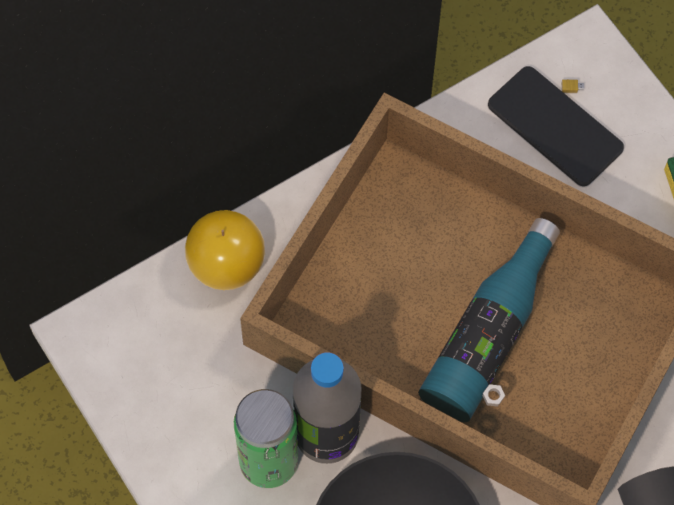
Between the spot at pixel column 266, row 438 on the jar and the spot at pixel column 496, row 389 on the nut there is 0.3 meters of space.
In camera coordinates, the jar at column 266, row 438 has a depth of 1.9 meters.
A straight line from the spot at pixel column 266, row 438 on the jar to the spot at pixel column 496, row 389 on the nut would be 0.3 meters long.
